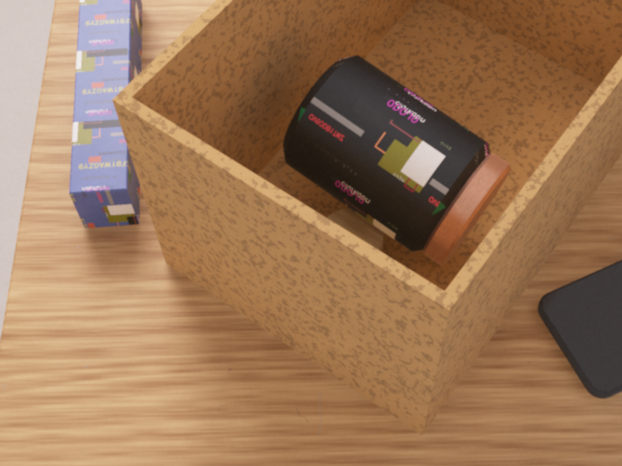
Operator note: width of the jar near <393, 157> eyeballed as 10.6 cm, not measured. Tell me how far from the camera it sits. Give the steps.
Actual size ≈ 7.7 cm
Edge pixels: (354, 211), (429, 103)
Size in pixels = √((429 − 354)² + (211 − 103)²) = 131 px
Focal length ≈ 980 px
Distance from the camera = focal length × actual size ÷ size in pixels = 980 × 7.7 ÷ 131 = 57.6 cm
